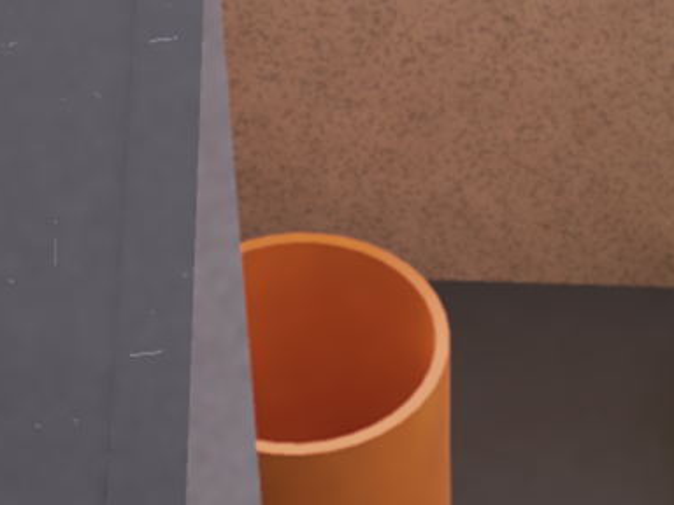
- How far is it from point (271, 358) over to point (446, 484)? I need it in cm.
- about 5.9cm
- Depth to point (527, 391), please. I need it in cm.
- about 87cm
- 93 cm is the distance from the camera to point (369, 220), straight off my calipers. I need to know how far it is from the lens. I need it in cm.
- 93cm
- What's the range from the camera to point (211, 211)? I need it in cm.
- about 52.8cm
